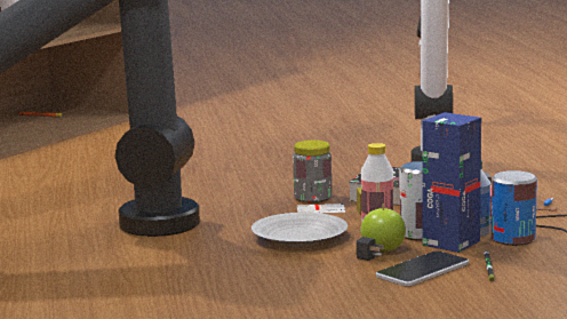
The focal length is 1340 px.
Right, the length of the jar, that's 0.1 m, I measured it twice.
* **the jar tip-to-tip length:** 0.1 m
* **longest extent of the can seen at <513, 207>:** 0.1 m
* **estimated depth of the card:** 2.1 m
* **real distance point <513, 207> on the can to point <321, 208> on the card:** 0.4 m
